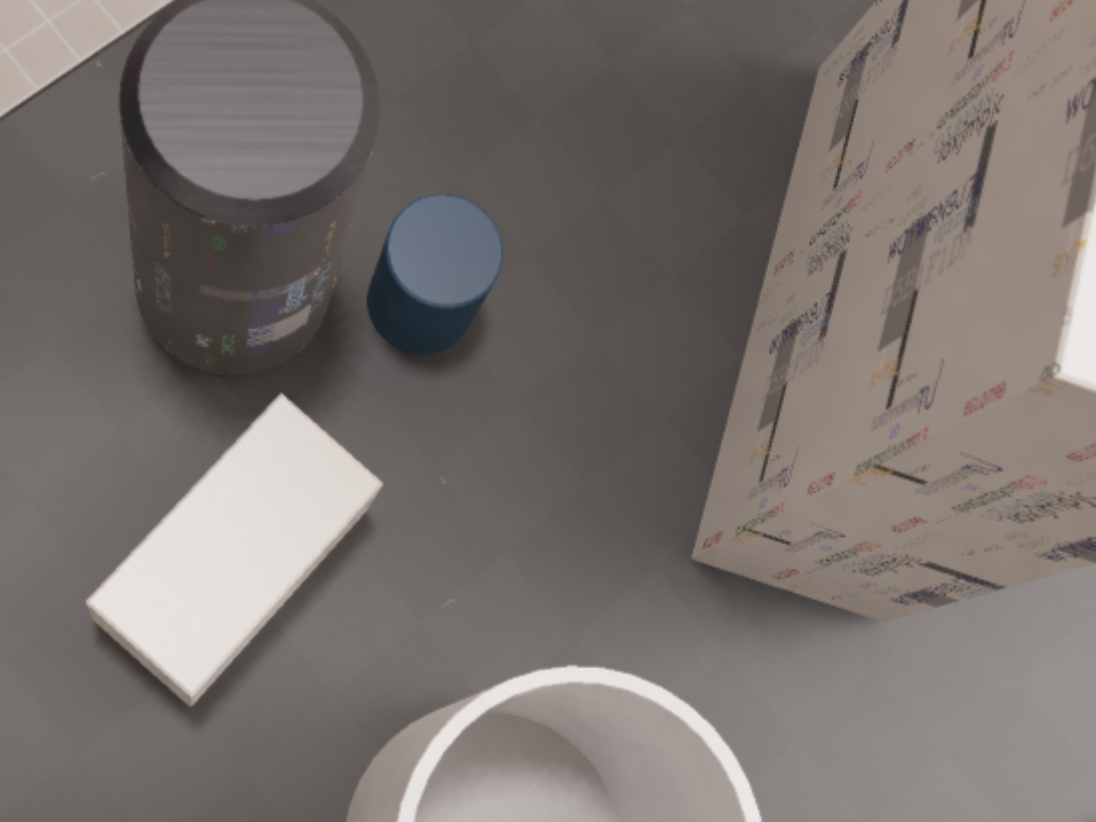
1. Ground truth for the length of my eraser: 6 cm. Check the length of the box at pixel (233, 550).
approximately 7 cm
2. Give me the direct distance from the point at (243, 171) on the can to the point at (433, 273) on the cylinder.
approximately 10 cm
